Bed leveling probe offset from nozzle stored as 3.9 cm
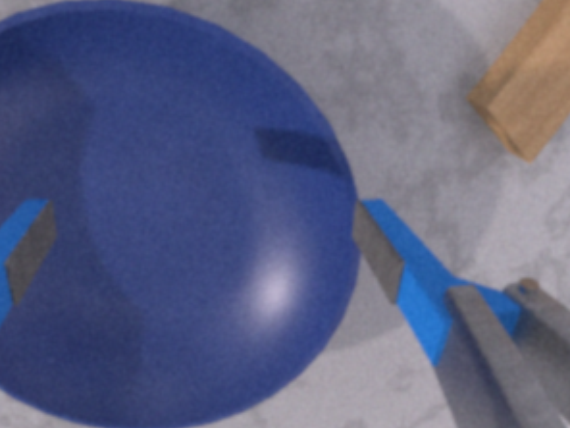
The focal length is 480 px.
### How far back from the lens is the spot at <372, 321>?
About 21 cm from the camera.

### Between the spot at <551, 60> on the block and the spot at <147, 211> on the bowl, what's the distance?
That's roughly 16 cm.

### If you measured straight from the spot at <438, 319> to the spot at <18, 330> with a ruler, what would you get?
Around 15.8 cm.

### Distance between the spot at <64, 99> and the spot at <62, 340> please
Close to 9.8 cm.

